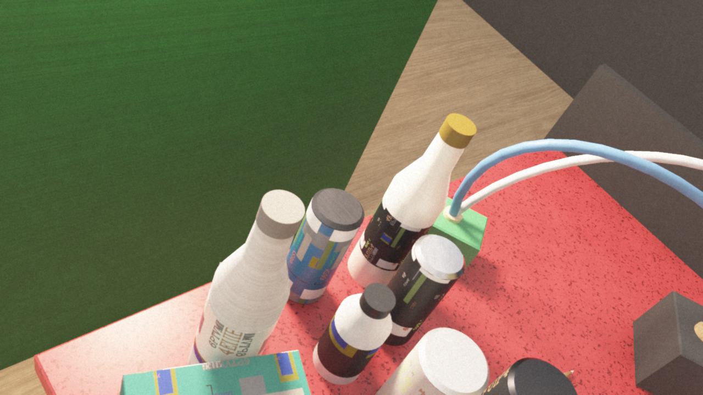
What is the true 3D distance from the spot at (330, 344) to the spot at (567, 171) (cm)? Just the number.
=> 61
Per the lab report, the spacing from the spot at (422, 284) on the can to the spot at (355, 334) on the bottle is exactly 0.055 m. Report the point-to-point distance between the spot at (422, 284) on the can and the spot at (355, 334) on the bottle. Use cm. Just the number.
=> 5.5
